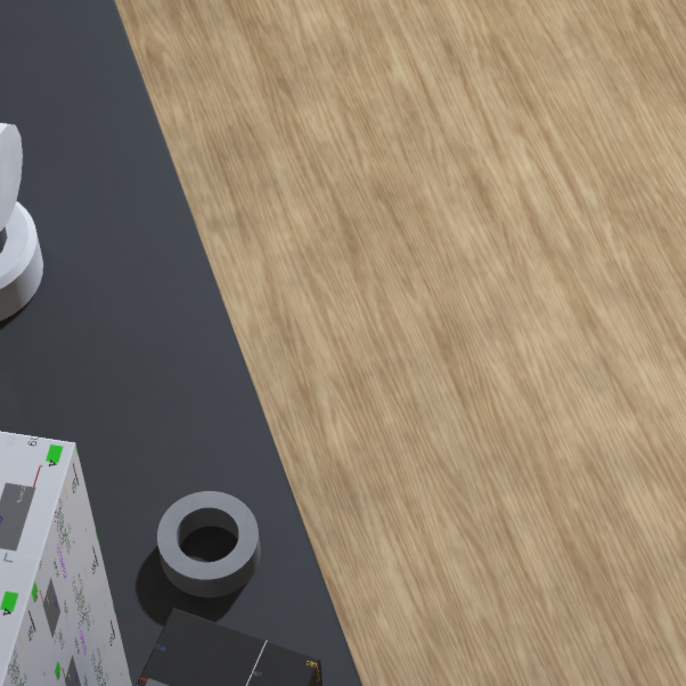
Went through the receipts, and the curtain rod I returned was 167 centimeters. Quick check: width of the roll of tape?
5 centimeters

